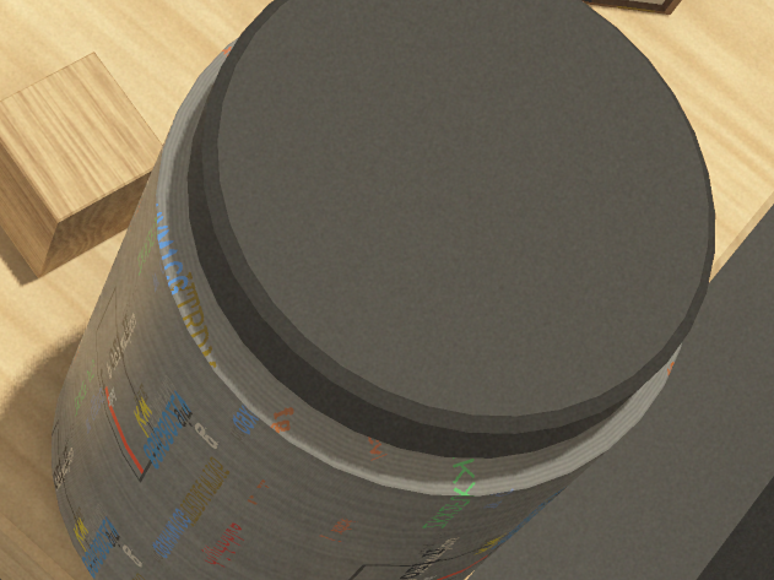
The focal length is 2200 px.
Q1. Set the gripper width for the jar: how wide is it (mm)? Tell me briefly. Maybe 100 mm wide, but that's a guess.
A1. Roughly 85 mm.

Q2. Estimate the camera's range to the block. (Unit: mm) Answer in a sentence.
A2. The block sits about 448 mm away.

